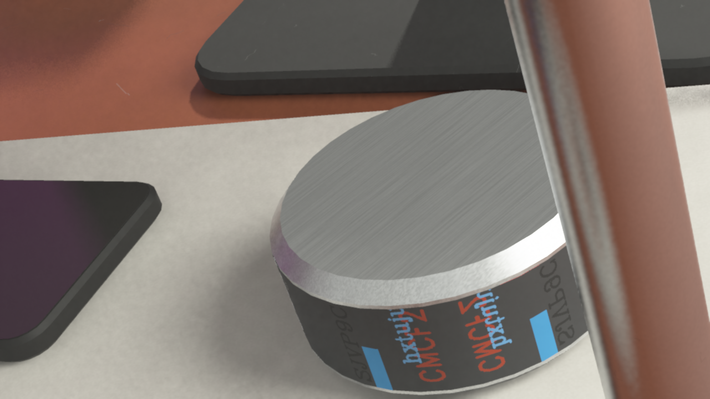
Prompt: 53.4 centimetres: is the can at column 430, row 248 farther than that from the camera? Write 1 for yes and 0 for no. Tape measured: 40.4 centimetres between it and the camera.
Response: 0

